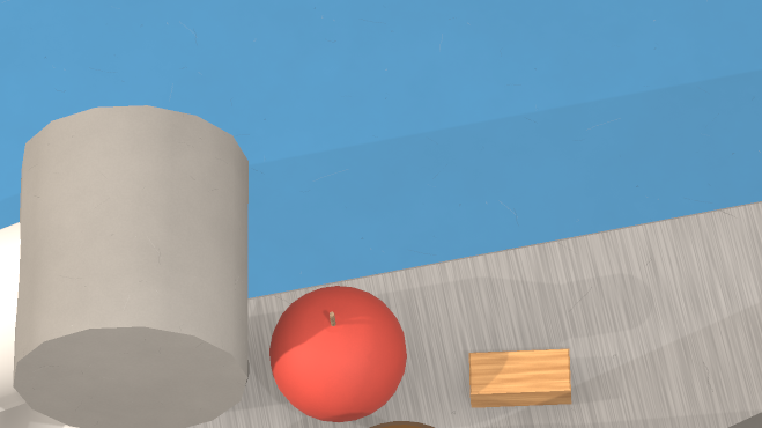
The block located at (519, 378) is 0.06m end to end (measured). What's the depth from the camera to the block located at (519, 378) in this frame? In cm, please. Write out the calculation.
True size = 6.0 cm (as stated)
Opposite edges: (469, 380), (570, 376)
Size in pixels = √((570 − 469)² + (380 − 376)²) = 101 px
Focal length ≈ 3430 px
Depth = focal length × true size ÷ size in pixels = 3430 × 6.0 ÷ 101 = 203.8 cm
